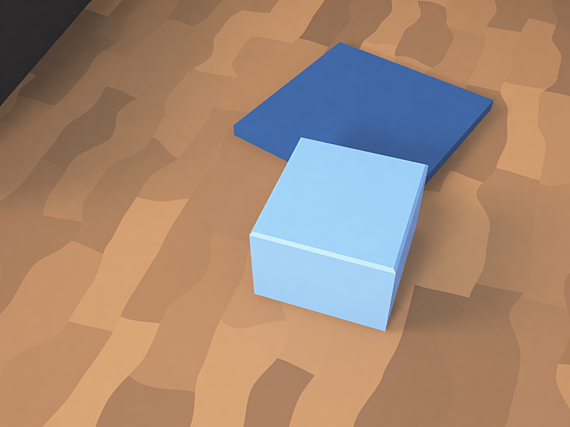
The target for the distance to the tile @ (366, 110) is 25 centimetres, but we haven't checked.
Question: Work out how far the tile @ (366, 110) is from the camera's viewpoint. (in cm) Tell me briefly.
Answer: Depth: 30.2 centimetres.

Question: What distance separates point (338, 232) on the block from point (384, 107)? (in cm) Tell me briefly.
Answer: 11.4 centimetres

